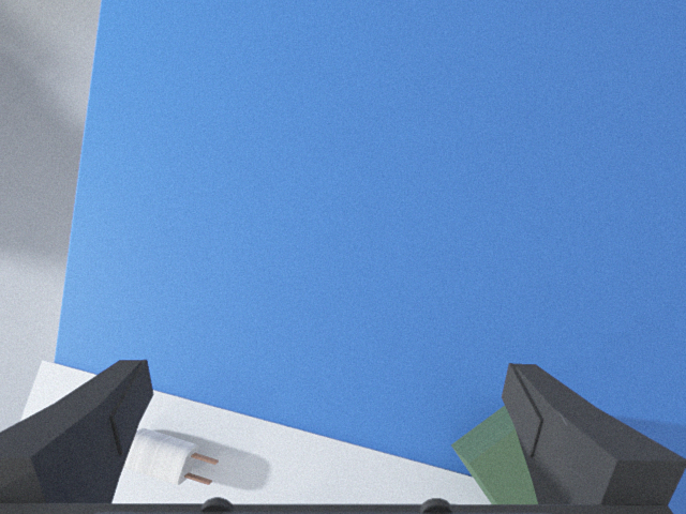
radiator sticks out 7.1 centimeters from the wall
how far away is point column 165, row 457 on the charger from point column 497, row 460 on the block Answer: Around 20 centimeters.
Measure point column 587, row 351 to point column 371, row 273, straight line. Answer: Around 16 centimeters.
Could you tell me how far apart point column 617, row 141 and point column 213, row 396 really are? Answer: Around 35.1 centimeters.
